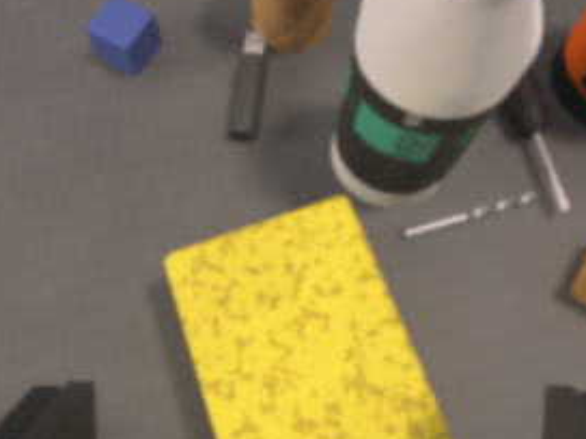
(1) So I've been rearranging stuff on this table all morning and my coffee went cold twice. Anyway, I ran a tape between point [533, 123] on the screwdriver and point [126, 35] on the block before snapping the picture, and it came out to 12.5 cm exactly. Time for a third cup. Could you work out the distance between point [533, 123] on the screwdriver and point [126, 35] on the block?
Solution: 12.5 cm
